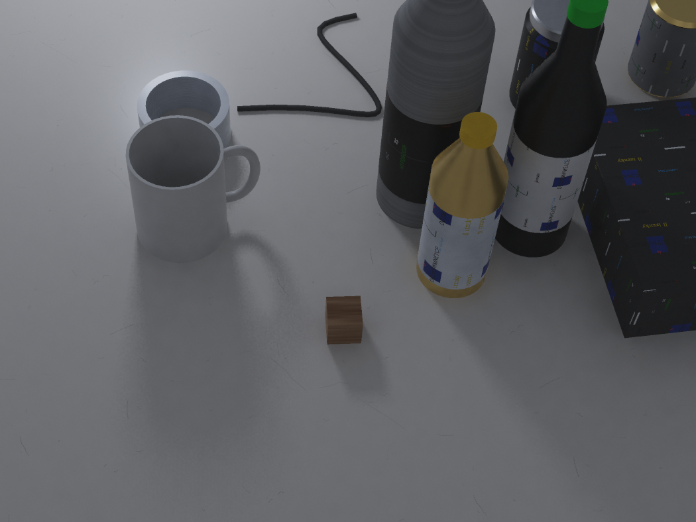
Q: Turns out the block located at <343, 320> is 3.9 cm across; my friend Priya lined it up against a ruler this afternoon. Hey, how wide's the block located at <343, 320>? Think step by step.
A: Physical size = 3.9 cm, as given
No estimate is needed, so the answer is 3.9 cm.
